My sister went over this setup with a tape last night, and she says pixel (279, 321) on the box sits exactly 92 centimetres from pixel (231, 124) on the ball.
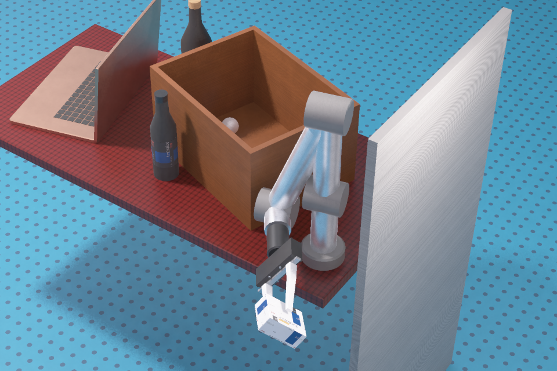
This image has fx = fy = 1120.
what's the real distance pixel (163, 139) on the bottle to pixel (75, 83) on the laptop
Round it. 59 centimetres
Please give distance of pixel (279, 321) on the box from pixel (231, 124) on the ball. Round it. 92 centimetres
